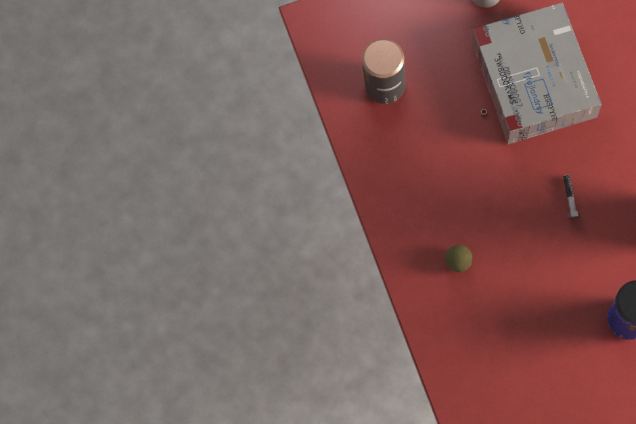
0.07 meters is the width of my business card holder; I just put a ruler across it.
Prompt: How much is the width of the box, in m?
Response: 0.16 meters or so.

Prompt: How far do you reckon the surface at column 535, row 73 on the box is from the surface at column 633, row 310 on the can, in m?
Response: About 0.42 meters apart.

